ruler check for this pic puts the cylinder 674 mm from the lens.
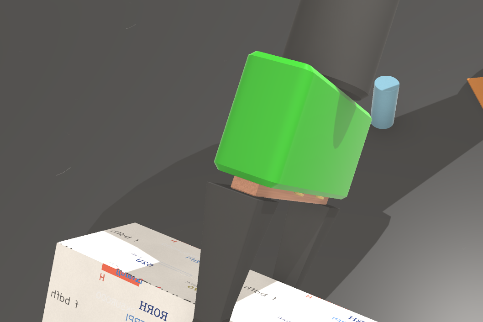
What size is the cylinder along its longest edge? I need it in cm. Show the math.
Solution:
Distance from the camera ≈ 67.4 cm (your figure)
Opposite edges: (380, 128), (388, 75)
Apparent size = √((388 − 380)² + (128 − 75)²) = 54 px
Focal length ≈ 600 px
Actual size = distance from the camera × apparent size / focal length = 67.4 × 54 / 600 = 6.1 cm
